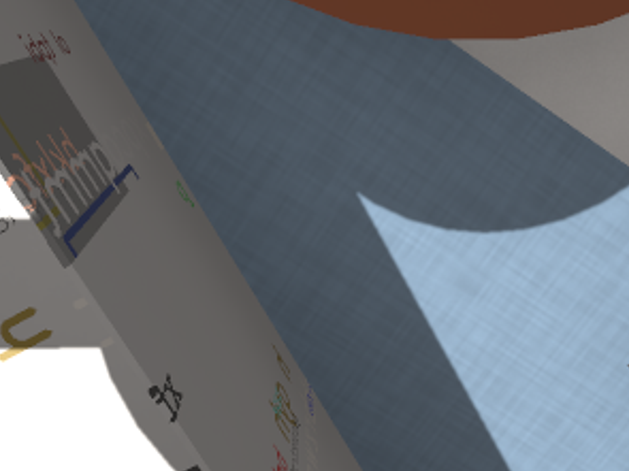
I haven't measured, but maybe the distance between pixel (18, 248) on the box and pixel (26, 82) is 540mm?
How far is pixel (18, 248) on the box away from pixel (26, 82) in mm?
32mm or so.

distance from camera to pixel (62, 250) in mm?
Maybe 107mm.

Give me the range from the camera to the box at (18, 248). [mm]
The depth is 105mm.

